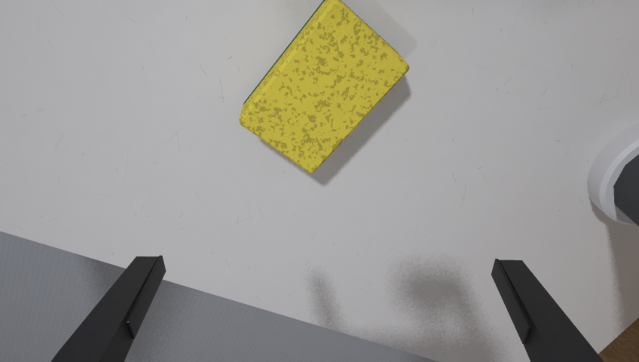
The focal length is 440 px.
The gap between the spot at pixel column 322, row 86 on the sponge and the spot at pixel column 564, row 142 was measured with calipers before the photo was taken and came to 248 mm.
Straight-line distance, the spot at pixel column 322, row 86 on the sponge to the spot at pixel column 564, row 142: 248 mm.
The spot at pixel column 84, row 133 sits 387 mm from the camera.
